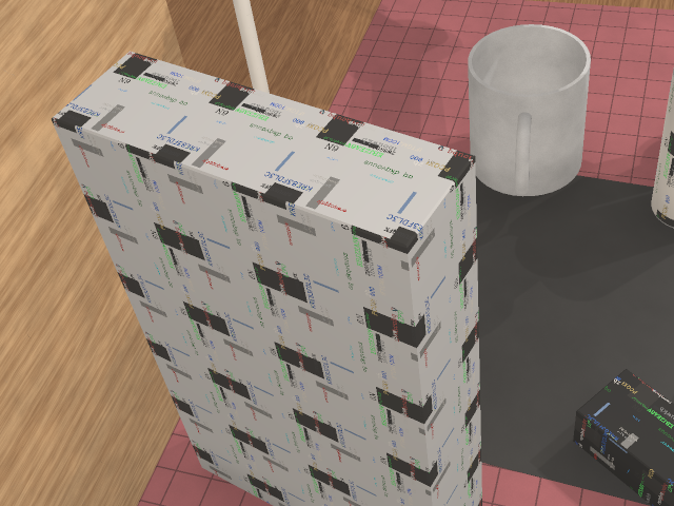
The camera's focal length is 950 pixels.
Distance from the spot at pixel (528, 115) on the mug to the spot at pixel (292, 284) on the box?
35.9 cm
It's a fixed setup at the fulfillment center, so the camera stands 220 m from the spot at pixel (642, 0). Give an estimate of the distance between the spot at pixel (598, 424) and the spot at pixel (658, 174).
22.2 cm
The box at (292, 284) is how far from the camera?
40.1 cm
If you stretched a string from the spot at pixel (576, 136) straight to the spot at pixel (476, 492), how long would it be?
31.8 cm
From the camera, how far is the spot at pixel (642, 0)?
About 215.2 cm, going by the photo. Is 220 m a typo?
